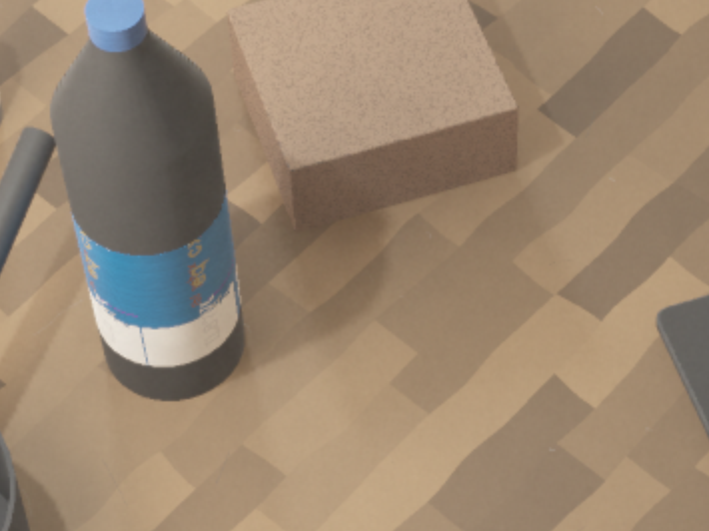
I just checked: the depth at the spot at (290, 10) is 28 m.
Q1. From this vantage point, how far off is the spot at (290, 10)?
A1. That 28 m doesn't fit this picture. I'd estimate 1.48 m.

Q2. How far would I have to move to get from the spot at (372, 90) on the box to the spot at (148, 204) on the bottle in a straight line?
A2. My estimate is 0.26 m.

